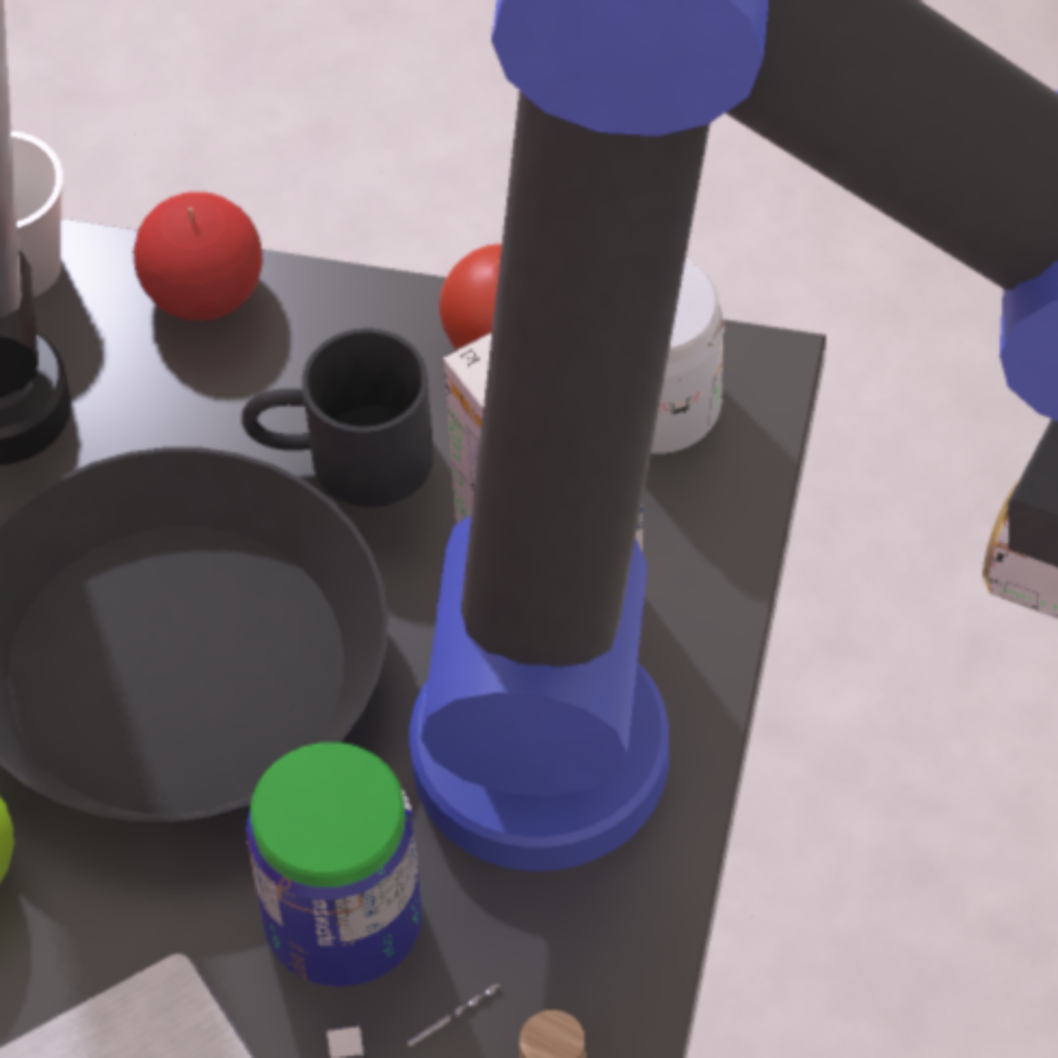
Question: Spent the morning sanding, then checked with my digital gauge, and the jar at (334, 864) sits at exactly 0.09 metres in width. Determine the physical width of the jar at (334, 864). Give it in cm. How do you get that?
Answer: Physical size = 9.0 cm (your figure)
Answer: 9.0 cm
